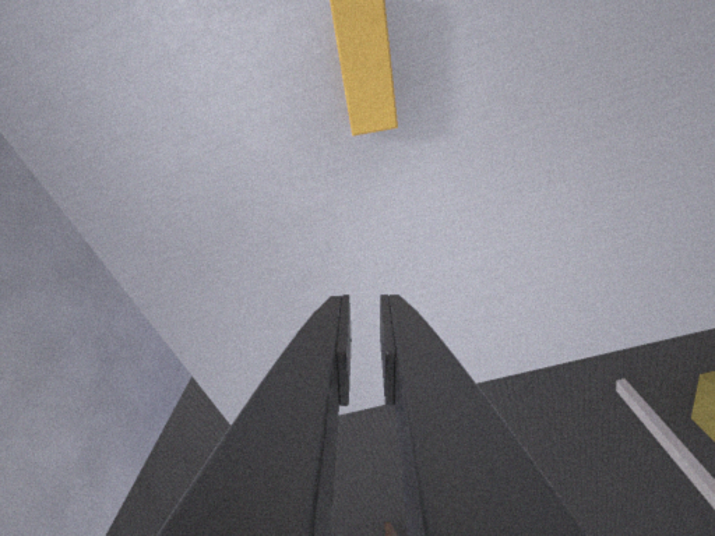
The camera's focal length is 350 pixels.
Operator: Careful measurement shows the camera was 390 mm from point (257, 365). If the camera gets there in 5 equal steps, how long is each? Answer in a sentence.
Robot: That would be 78 mm.
